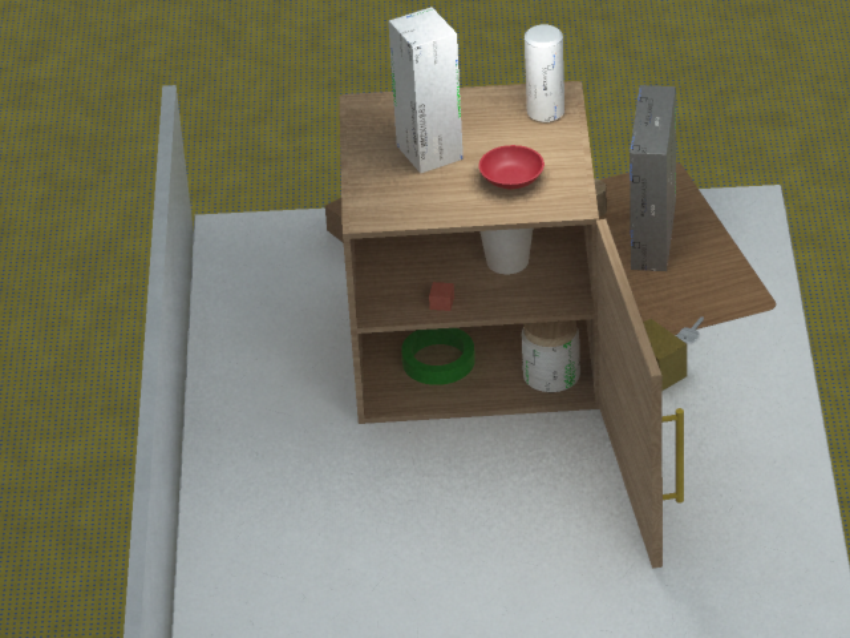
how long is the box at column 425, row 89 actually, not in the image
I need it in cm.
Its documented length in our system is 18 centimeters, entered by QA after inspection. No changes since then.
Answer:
18 cm
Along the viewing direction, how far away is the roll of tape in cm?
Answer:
368 cm
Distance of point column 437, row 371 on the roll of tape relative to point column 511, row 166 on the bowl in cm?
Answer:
27 cm
